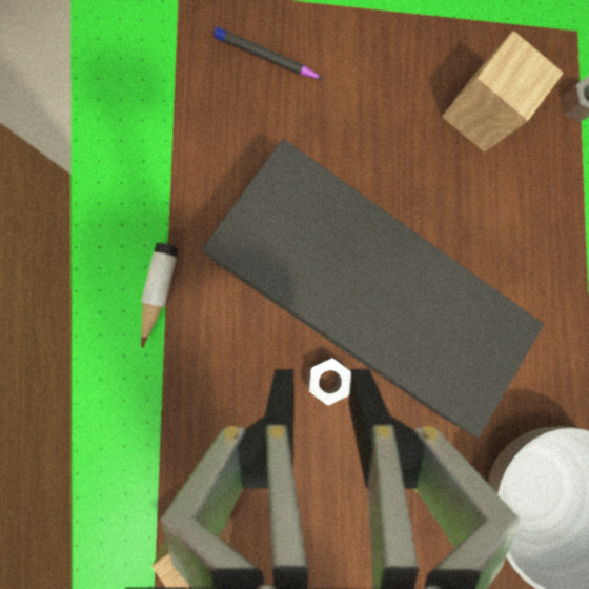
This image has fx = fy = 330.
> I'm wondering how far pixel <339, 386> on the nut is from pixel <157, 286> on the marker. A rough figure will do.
17 cm
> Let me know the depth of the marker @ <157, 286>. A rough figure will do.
26 cm
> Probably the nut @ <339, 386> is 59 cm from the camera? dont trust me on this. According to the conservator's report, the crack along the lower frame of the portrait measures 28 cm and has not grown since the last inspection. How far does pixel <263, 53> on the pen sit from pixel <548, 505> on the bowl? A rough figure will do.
48 cm
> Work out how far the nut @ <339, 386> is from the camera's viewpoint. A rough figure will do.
28 cm
